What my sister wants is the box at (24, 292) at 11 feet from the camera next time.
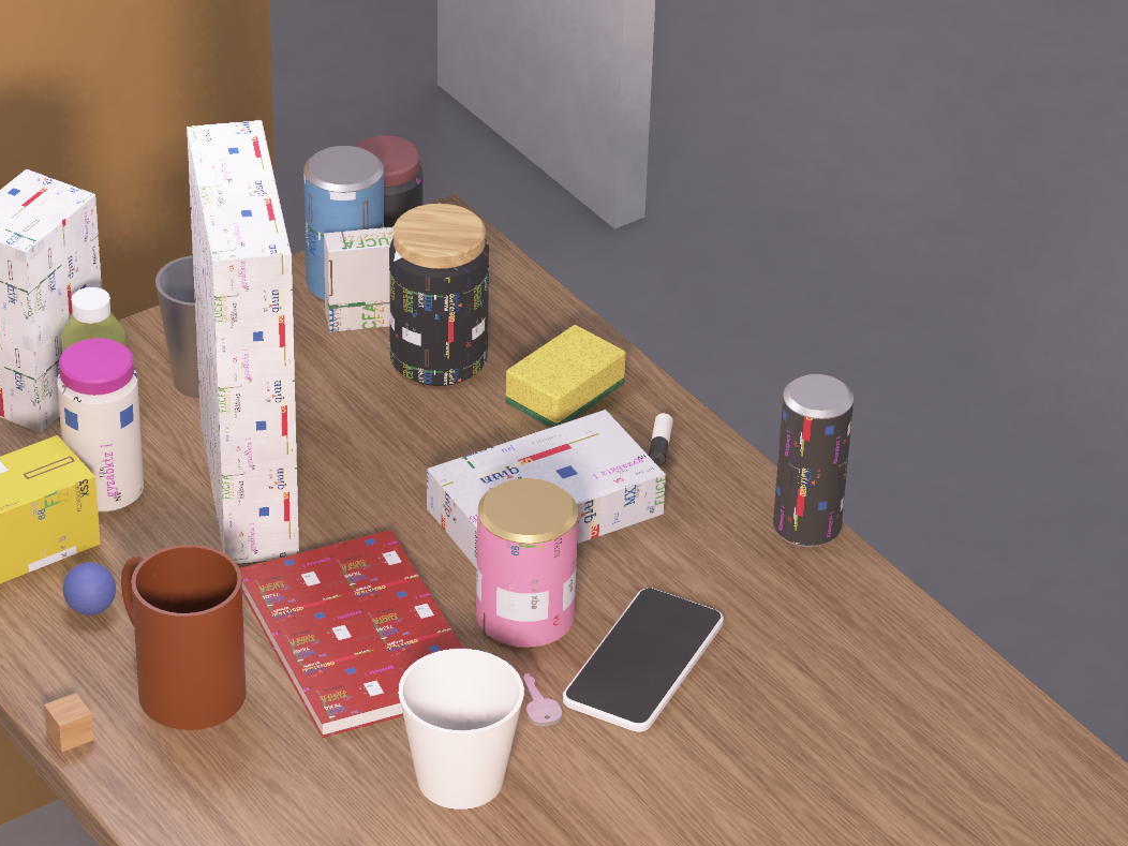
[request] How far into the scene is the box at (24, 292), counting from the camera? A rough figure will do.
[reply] 9 feet
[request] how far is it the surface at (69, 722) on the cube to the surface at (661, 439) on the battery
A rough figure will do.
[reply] 2 feet
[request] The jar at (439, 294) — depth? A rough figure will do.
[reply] 9 feet
